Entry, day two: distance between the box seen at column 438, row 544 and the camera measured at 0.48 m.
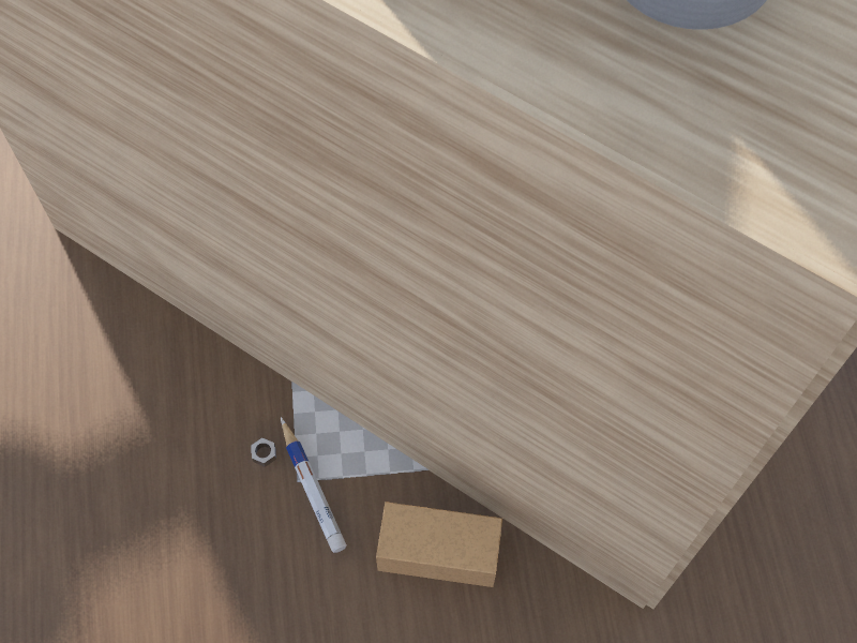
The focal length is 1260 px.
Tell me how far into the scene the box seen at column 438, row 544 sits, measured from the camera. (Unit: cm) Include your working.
Depth = 48.0 cm (given)
So the depth is 48.0 cm.
